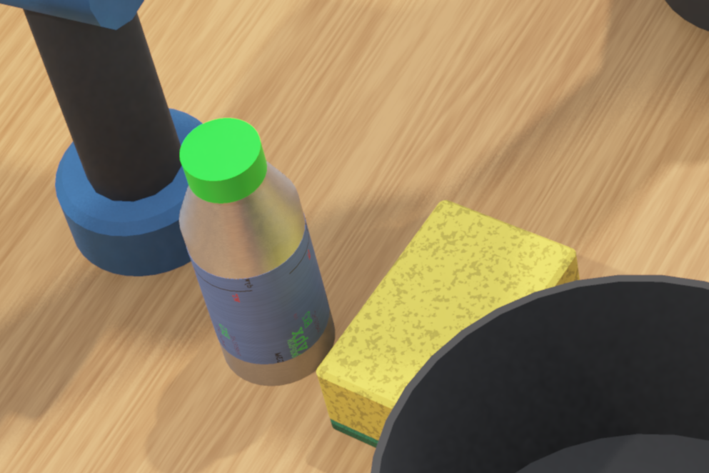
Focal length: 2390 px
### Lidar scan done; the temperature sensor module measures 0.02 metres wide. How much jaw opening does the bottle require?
Probably around 0.045 metres.

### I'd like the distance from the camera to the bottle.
Its depth is about 0.881 metres.

